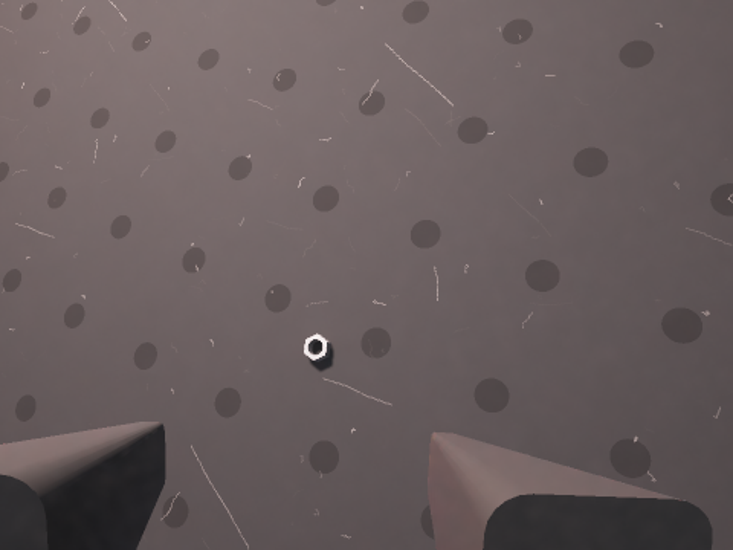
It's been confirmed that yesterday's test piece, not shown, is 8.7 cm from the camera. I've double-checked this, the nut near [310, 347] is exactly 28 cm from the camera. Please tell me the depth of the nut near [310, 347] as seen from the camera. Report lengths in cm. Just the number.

28

